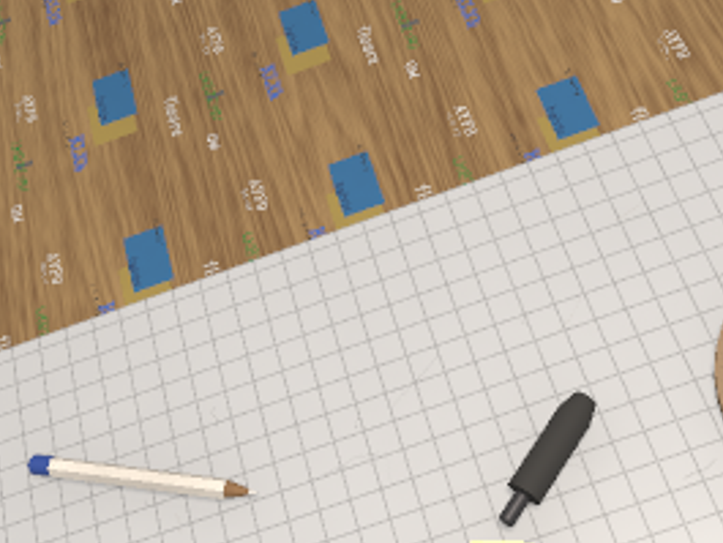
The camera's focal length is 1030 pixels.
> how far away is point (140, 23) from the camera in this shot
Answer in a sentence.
Measured from the camera, point (140, 23) is 69.2 in away.
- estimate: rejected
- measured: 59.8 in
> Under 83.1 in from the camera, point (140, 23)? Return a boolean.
true
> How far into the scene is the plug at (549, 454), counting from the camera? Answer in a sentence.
The distance between the lens and the plug at (549, 454) is 10.7 in.
